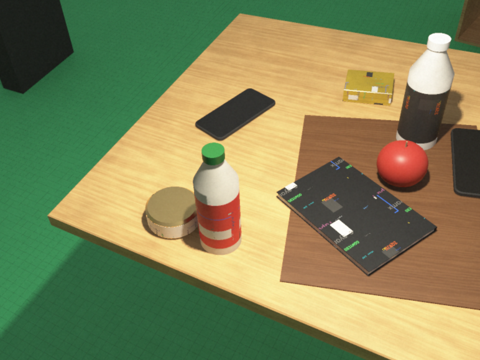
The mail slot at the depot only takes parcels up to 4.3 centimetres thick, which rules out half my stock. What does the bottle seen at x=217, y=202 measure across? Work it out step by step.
Distance ≈ 75.0 cm
Edge pixels: (195, 200), (239, 197)
Size in pixels = √((239 − 195)² + (200 − 197)²) = 44 px
Focal length ≈ 560 px
Actual size = distance × size in pixels / focal length = 75.0 × 44 / 560 = 5.9 cm
